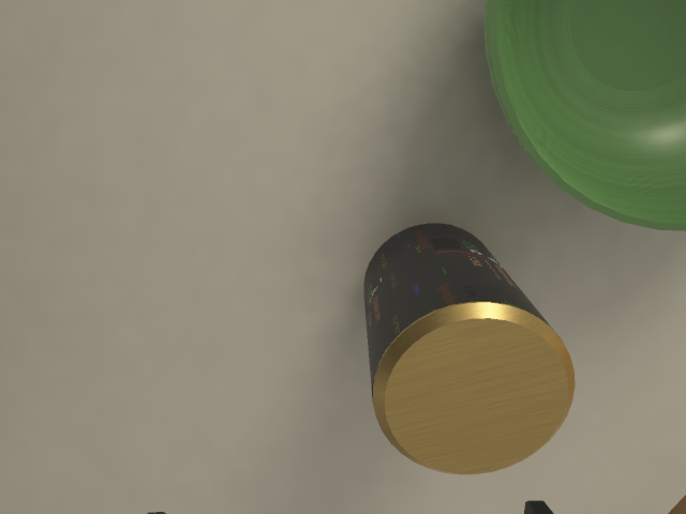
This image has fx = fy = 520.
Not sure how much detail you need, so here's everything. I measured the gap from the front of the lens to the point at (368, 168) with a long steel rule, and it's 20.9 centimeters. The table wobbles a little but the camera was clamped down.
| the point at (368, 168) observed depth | 20.9 centimeters |
